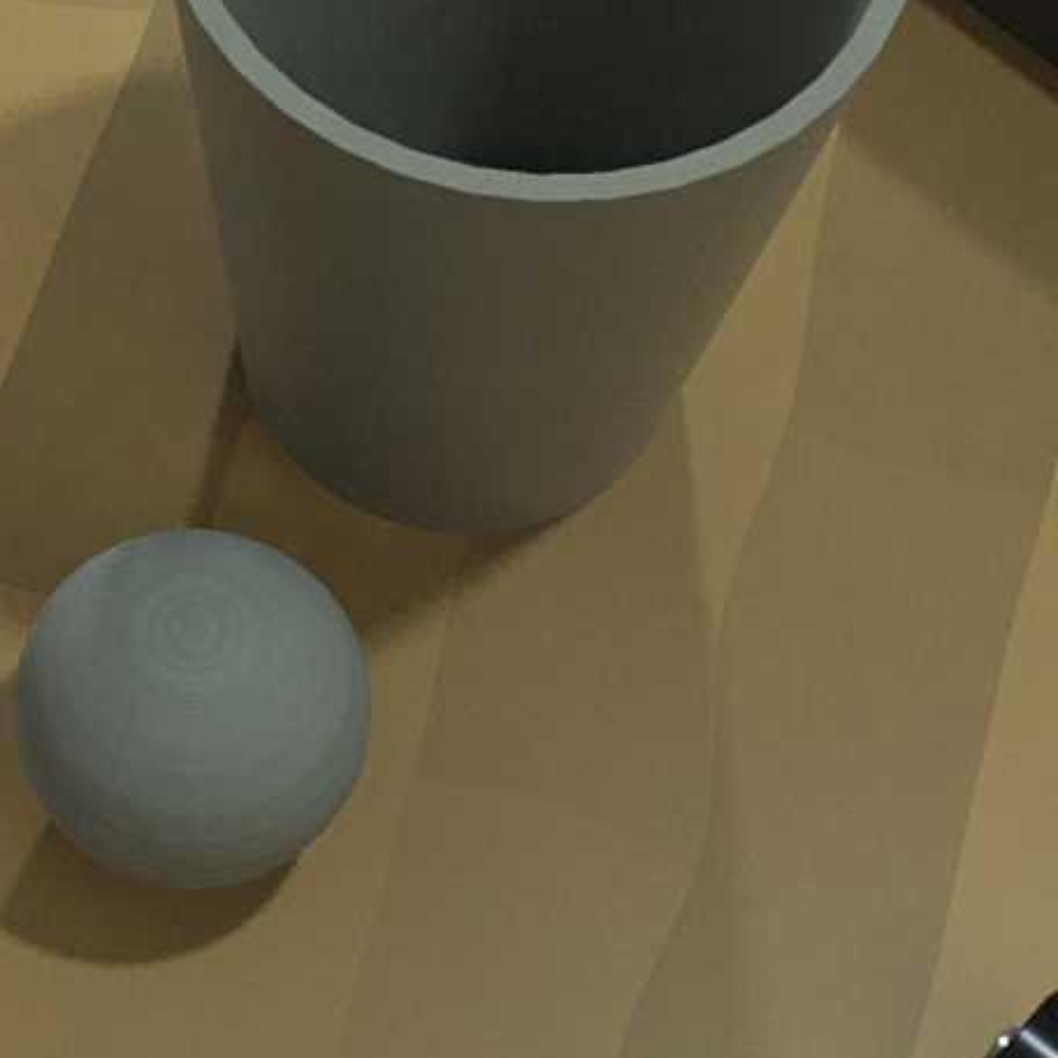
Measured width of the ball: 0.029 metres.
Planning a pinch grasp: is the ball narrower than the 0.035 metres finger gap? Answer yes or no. Yes.
